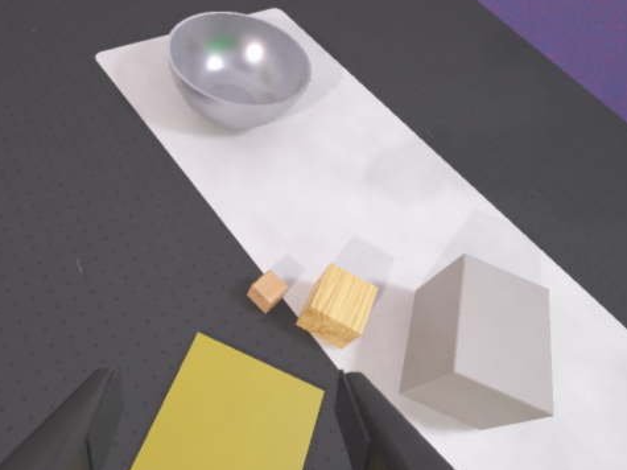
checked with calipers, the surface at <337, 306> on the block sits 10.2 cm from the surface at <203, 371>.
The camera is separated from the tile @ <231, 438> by 25.5 cm.
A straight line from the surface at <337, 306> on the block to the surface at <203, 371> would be 10.2 cm long.
